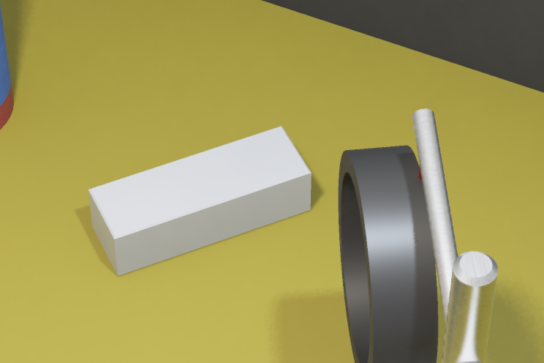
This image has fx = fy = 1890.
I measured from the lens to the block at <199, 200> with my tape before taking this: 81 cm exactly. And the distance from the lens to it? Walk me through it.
Distance from the camera ≈ 81.0 cm (as stated)
Answer: 81.0 cm
